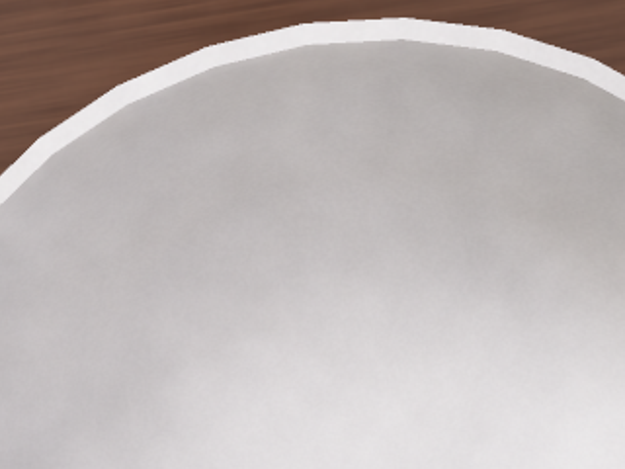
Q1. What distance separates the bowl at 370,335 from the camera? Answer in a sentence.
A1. Seen from the camera, the bowl at 370,335 lies at a depth of 191 mm.

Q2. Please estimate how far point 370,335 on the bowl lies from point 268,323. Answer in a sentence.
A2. Taking depth into account, point 370,335 on the bowl and point 268,323 are 21 mm apart.

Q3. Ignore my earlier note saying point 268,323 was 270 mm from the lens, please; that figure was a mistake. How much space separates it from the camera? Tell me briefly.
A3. The camera depth at point 268,323 is 188 mm.

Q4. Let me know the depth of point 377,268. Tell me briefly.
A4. In camera coordinates, point 377,268 has a depth of 187 mm.

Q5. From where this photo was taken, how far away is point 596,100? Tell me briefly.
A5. The depth of point 596,100 is 149 mm.

